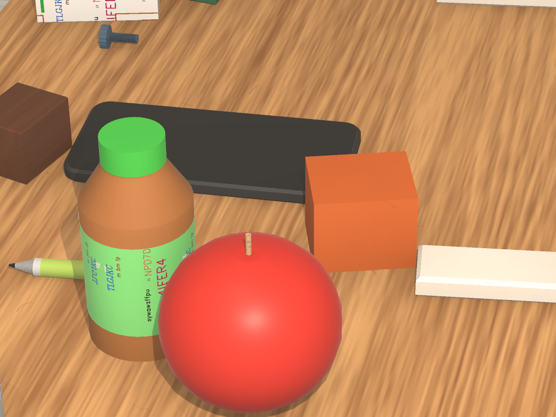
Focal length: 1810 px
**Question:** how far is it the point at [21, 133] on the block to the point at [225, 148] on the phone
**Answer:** 111 mm.

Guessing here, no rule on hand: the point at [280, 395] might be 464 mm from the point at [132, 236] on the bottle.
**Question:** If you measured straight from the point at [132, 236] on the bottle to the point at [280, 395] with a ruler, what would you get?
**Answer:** 97 mm.

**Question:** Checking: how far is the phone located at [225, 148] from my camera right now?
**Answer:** 982 mm.

